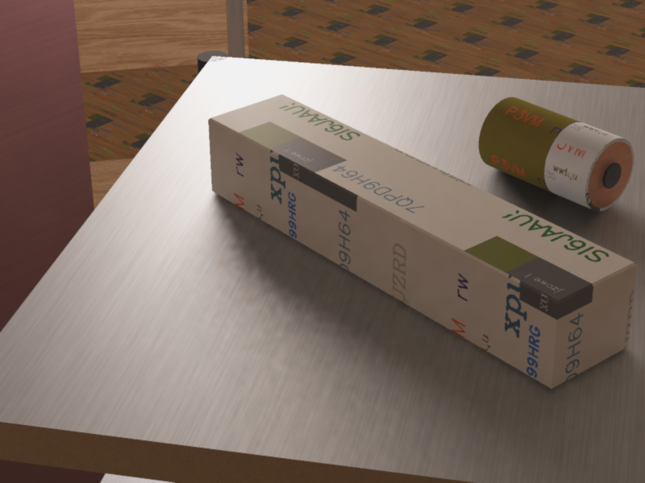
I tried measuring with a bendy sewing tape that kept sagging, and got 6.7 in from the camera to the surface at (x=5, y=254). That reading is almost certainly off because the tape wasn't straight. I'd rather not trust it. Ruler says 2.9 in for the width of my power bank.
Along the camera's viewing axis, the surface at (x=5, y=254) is 52.4 in out.
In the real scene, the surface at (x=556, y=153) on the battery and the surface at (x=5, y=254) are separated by 32.3 in, point to point.
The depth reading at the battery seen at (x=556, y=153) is 24.1 in.
